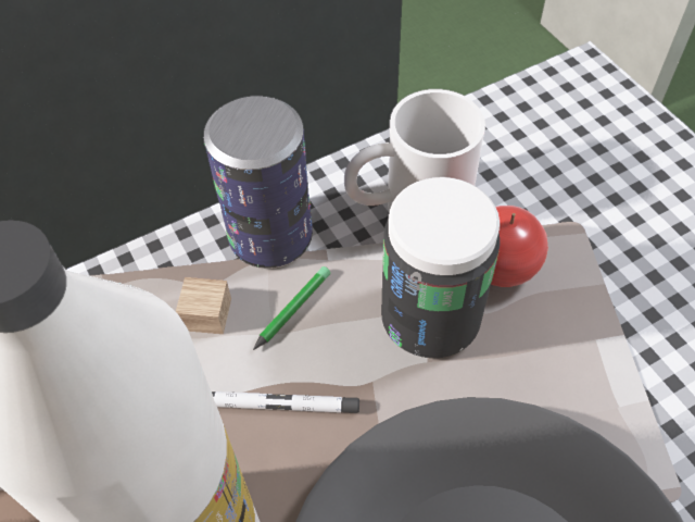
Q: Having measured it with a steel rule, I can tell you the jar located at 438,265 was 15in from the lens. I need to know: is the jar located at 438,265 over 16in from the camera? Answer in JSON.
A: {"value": false}
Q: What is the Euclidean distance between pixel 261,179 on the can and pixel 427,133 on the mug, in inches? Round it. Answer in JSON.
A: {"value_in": 5}
